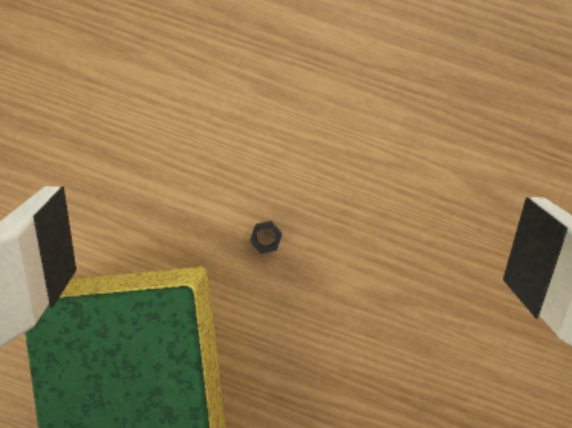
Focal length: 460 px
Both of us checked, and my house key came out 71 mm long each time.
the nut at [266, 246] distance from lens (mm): 208
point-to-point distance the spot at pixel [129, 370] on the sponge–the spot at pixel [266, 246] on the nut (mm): 76
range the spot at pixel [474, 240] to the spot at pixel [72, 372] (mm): 177
